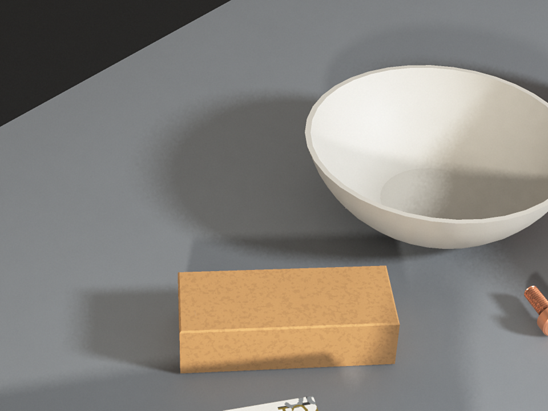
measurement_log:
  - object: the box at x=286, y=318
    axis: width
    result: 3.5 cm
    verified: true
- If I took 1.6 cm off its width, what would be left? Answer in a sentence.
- That comes to 1.9 cm.
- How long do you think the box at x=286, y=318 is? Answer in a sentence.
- Along its longest axis, the box at x=286, y=318 measures 7.3 cm.
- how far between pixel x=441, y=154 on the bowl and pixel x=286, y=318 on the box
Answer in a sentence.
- In the real scene, pixel x=441, y=154 on the bowl and pixel x=286, y=318 on the box are separated by 13.7 cm, point to point.
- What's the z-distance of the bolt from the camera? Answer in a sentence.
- The bolt has a depth from the camera of 44.2 cm.
